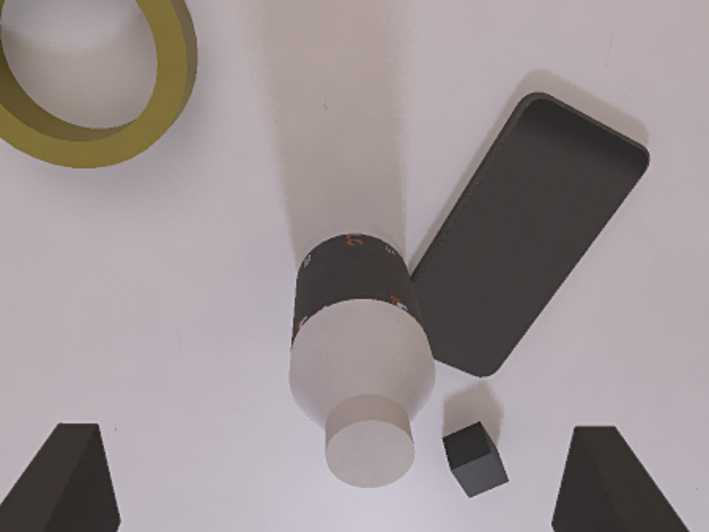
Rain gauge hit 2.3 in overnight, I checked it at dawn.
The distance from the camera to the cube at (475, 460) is 13.7 in.
